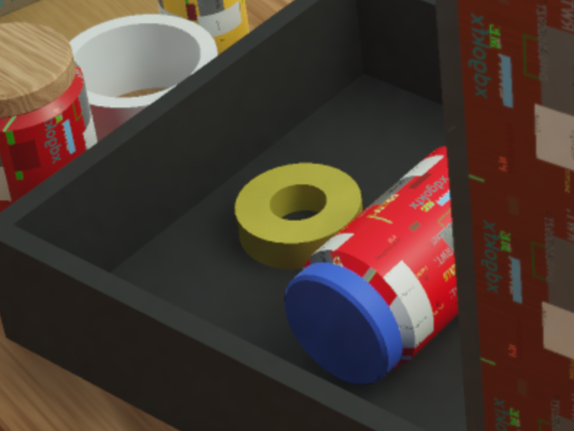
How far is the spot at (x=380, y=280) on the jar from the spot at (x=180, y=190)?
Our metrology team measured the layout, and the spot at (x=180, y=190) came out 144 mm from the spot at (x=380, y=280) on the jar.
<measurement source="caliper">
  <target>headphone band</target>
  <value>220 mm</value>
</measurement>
144 mm
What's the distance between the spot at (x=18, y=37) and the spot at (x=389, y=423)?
approximately 254 mm
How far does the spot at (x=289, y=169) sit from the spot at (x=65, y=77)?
approximately 105 mm
